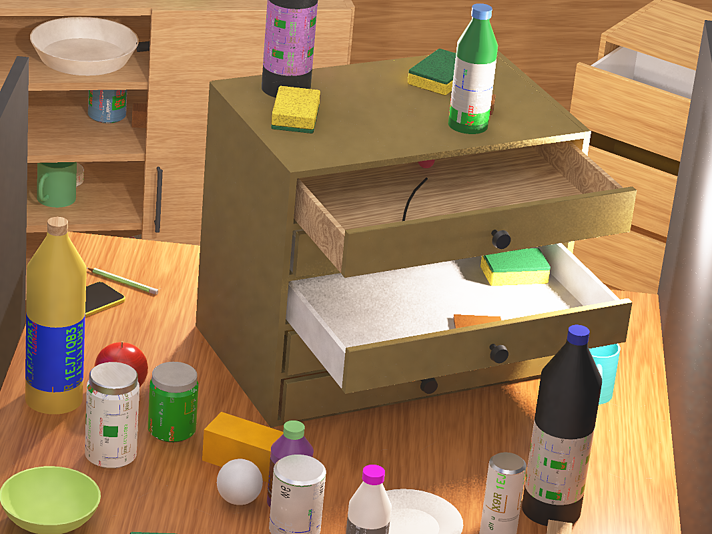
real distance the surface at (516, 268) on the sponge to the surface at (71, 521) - 0.8 m
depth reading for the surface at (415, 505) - 3.3 m
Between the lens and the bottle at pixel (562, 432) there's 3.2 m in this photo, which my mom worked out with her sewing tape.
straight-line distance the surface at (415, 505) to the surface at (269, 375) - 0.3 m
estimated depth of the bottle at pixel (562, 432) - 3.2 m
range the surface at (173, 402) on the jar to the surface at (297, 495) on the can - 0.3 m
